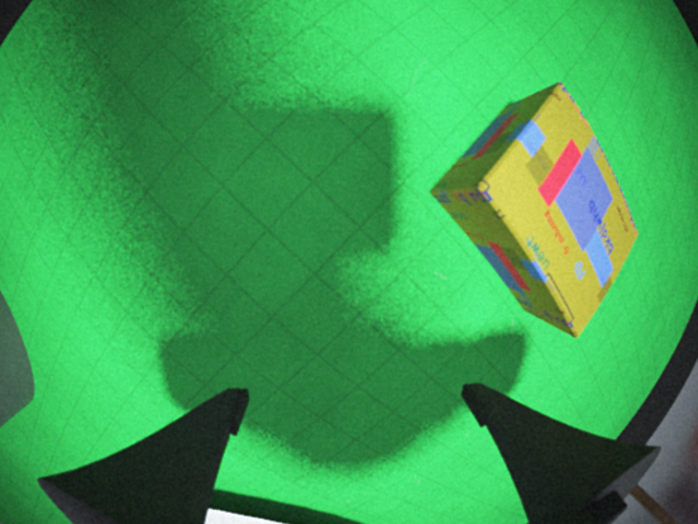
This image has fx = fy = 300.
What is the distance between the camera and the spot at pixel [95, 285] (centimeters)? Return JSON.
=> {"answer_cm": 8.3}
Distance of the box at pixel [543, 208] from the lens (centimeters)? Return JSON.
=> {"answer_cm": 6.4}
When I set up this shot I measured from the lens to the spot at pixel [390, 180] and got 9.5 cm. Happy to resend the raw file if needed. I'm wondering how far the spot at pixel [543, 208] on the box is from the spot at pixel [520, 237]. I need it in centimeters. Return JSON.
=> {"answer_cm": 1.1}
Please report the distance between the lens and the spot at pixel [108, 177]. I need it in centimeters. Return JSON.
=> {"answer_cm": 8.2}
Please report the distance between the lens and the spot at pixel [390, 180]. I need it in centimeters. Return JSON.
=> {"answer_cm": 9.5}
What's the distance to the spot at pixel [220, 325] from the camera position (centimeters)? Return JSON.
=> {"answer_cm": 9.7}
